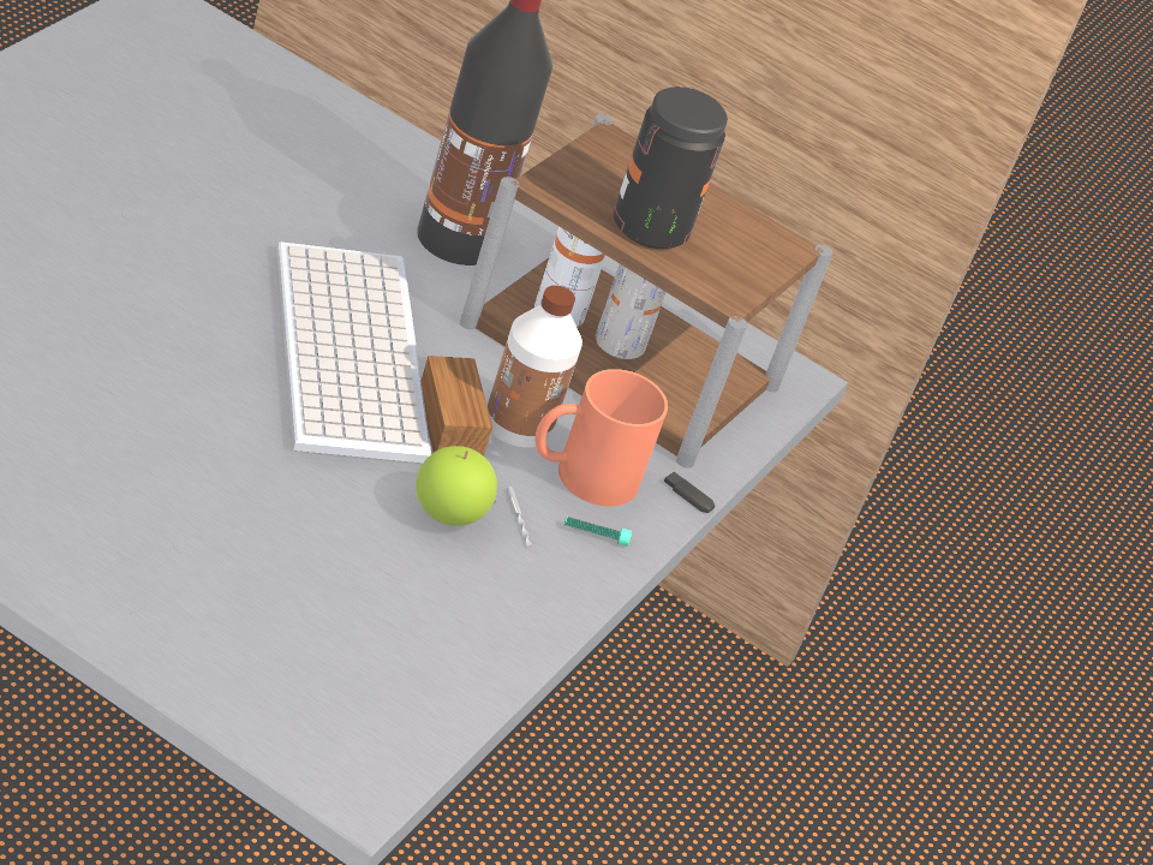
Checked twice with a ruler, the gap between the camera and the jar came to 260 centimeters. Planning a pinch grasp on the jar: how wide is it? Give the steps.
Distance from the camera ≈ 260.0 cm (given)
Edge pixels: (632, 155), (709, 180)
Apparent size = √((709 - 632)² + (180 - 155)²) = 81 px
Focal length ≈ 2650 px
Real size = distance from the camera · apparent size / focal length = 260.0 · 81 / 2650 = 7.9 cm
